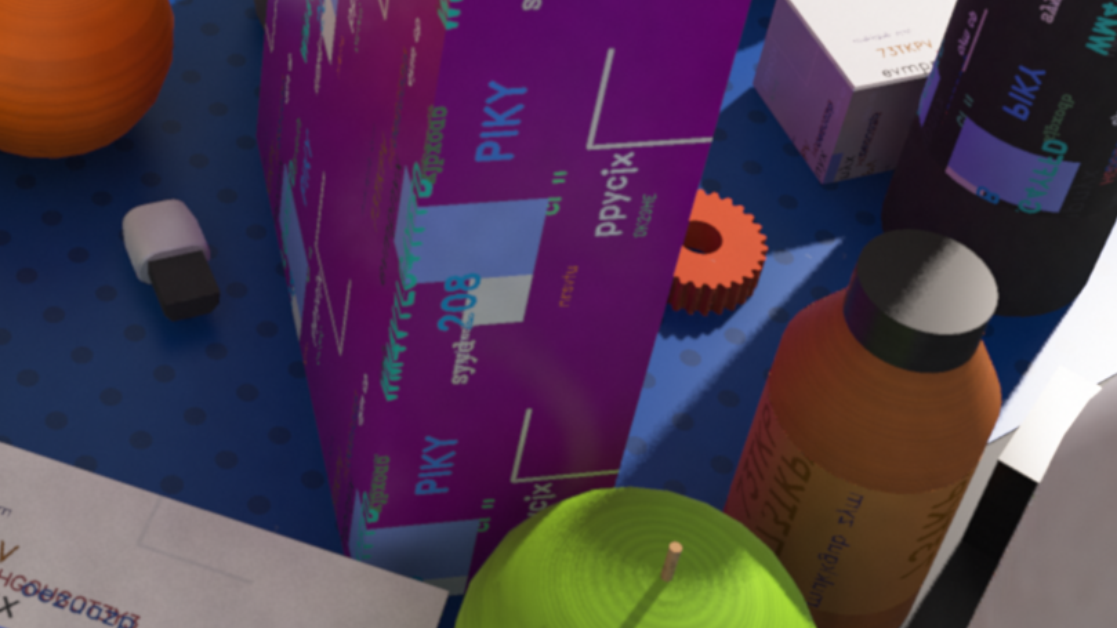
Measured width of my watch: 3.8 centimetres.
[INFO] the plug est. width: 2 centimetres
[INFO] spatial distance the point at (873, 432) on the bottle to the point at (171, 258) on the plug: 19.5 centimetres
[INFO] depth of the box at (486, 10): 39.8 centimetres
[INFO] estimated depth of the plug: 58.8 centimetres
